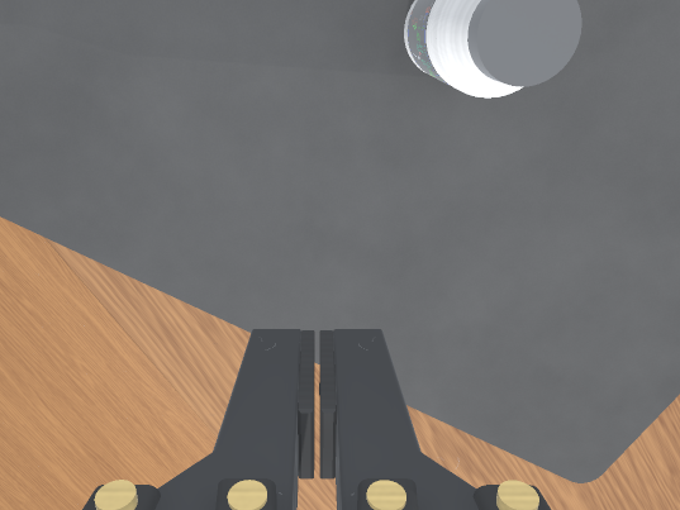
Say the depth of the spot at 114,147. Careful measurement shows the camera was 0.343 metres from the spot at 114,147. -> 0.343 metres
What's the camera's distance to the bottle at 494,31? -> about 0.191 metres
